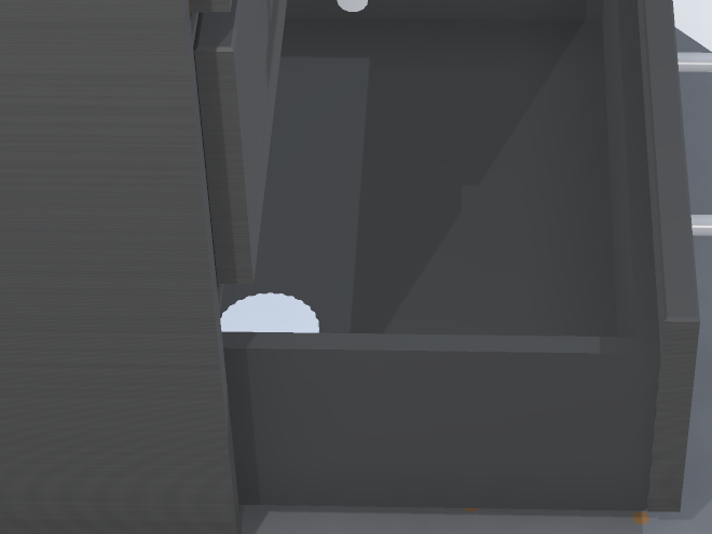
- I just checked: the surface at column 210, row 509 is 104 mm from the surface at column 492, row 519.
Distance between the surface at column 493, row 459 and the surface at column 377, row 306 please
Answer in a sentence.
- A string stretched from the surface at column 493, row 459 to the surface at column 377, row 306 would measure 112 mm.
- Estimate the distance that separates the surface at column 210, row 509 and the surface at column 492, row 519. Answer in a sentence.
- Going straight from the surface at column 210, row 509 to the surface at column 492, row 519 covers 104 mm.
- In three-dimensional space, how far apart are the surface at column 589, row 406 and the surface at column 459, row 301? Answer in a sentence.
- The segment joining the surface at column 589, row 406 and the surface at column 459, row 301 has a length of 124 mm.
